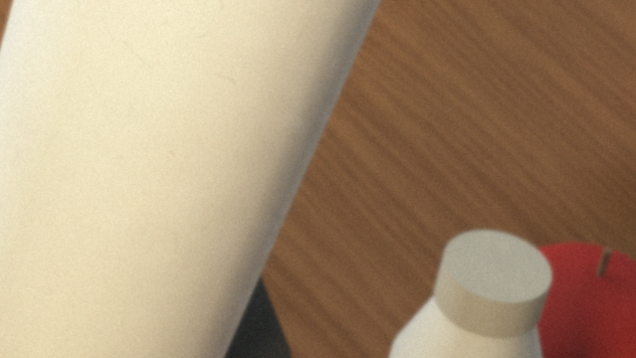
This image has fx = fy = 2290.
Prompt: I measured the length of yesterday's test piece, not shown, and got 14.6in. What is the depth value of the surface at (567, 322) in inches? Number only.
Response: 27.8

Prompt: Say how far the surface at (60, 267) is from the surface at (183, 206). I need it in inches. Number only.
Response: 1.5

